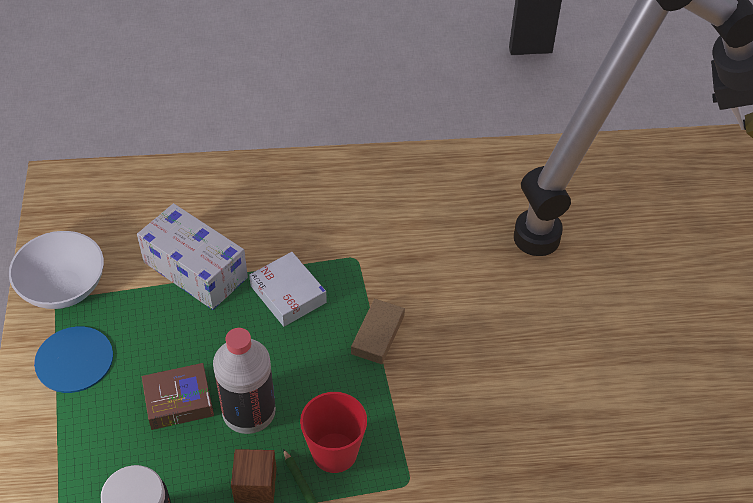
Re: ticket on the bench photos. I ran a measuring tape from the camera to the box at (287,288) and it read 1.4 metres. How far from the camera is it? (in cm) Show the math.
Distance ≈ 140.0 cm (given)
So the depth is 140.0 cm.
